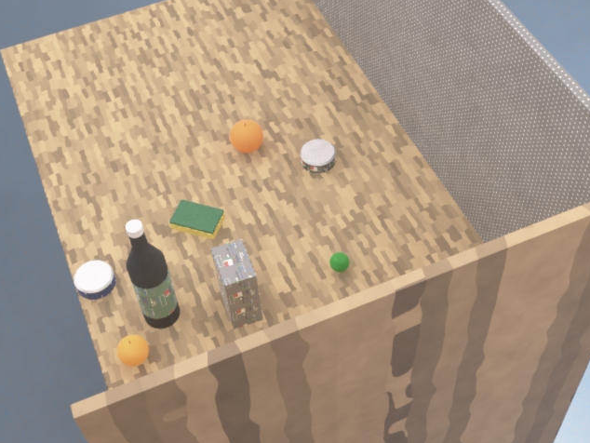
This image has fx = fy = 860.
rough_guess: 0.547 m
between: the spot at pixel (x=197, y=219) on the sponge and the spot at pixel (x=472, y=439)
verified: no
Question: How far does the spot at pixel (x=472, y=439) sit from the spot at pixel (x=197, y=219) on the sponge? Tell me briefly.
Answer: It comes to 0.752 m.

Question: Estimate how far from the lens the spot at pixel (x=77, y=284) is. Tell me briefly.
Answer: Maybe 1.833 m.

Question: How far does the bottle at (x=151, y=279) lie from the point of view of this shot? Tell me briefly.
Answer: Maybe 1.656 m.

